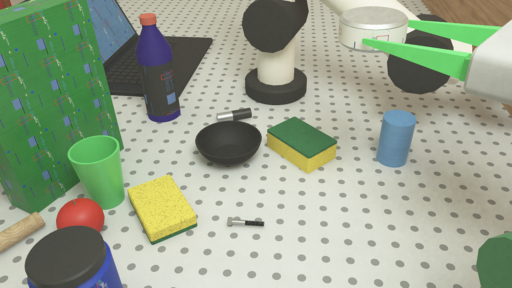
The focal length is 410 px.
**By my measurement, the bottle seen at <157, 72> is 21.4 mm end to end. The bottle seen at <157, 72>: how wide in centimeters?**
Approximately 6.6 cm.

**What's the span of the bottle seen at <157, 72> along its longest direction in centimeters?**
21.4 mm can't be right. It looks like about 21.4 cm.

